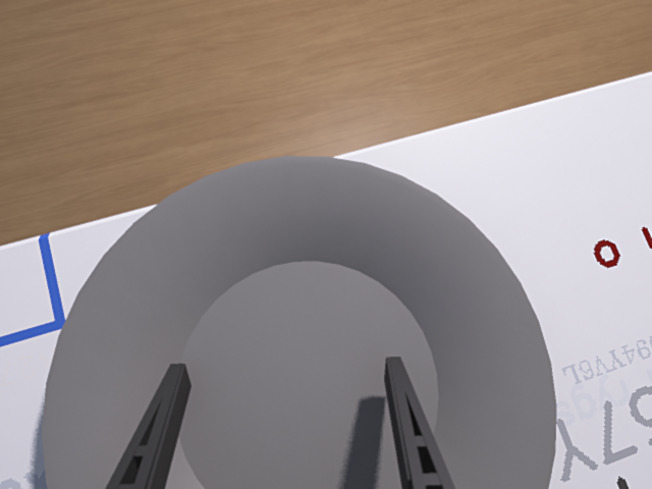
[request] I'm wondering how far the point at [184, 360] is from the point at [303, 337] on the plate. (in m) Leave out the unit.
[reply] 0.036
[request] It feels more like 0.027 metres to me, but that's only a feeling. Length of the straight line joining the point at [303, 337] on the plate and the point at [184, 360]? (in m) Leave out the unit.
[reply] 0.036
